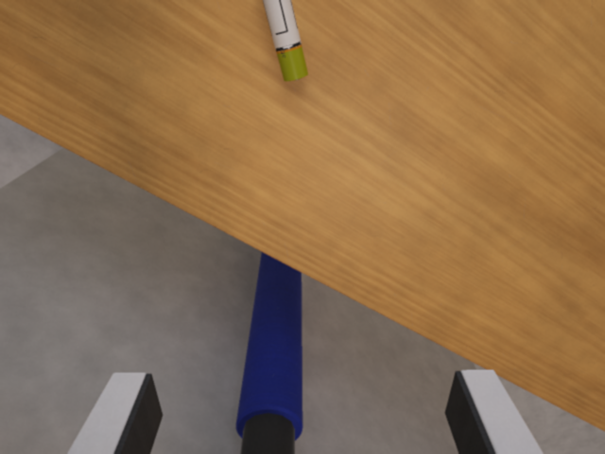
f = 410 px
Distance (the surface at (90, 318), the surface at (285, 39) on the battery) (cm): 52.8
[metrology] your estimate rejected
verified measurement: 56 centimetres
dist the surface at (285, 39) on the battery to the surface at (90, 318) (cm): 56
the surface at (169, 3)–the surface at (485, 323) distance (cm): 48.7
